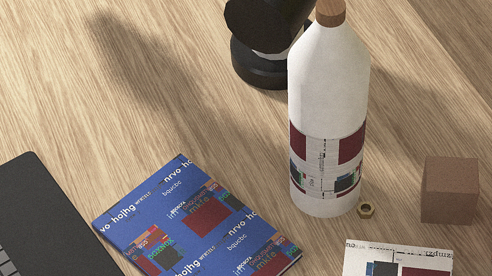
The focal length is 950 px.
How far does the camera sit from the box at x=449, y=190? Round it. It's about 110 centimetres away.
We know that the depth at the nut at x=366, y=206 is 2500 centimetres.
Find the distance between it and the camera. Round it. I think there's been a mix-up: it looks like 117 centimetres, not 2500 centimetres.
